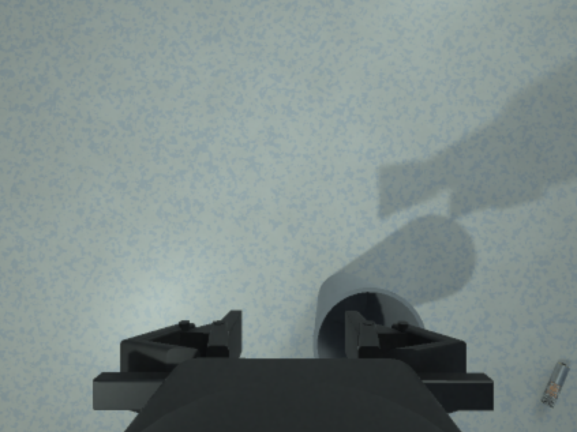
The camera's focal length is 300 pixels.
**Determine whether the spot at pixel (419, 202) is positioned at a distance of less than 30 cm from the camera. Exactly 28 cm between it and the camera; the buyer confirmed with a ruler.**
Yes.

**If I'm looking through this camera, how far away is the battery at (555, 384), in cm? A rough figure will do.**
27 cm.

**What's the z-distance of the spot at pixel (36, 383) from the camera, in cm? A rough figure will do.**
29 cm.

